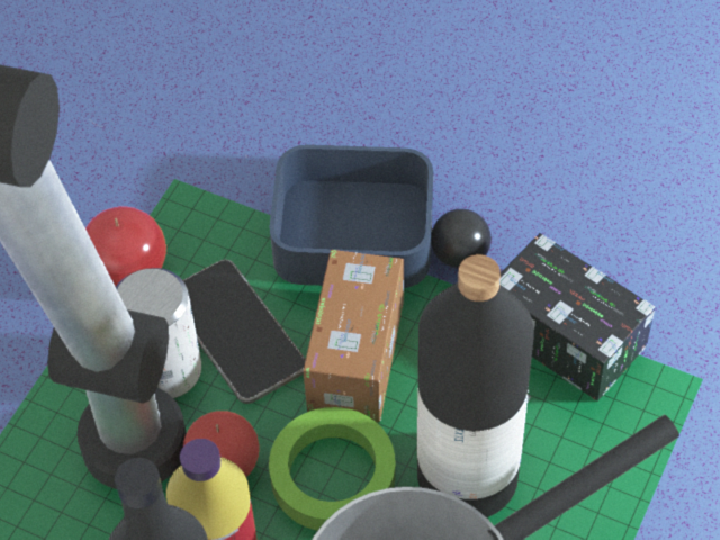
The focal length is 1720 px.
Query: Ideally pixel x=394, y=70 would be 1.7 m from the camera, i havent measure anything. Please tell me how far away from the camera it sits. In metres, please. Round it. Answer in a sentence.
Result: The depth is 1.77 m.
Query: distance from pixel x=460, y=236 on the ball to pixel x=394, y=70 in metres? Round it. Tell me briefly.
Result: ~0.26 m
